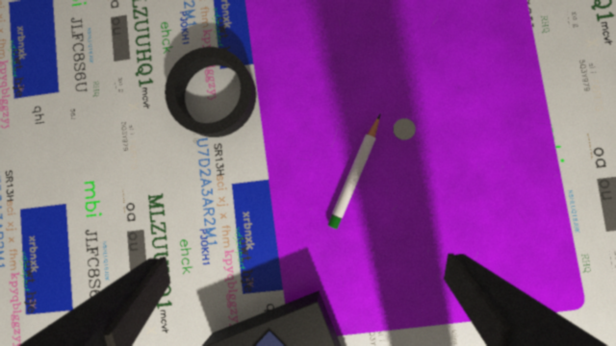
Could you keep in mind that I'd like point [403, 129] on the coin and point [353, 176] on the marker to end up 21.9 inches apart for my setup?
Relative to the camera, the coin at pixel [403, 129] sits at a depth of 14 inches.
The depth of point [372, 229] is 13.9 inches.
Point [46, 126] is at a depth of 15.4 inches.
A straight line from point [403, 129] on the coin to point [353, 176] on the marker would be 3.2 inches long.
